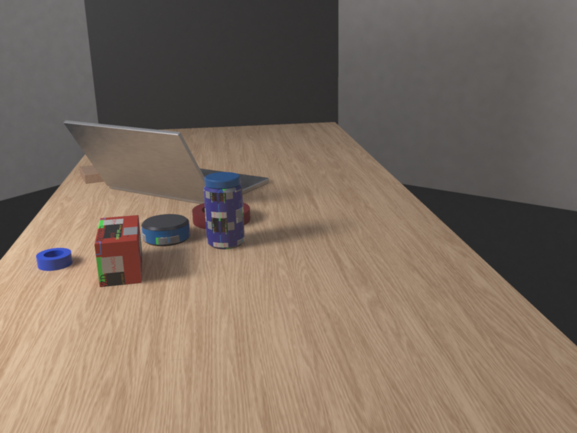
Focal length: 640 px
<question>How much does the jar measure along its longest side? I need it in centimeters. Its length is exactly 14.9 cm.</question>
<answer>14.9 cm</answer>
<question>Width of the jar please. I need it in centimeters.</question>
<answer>Around 7.3 cm</answer>
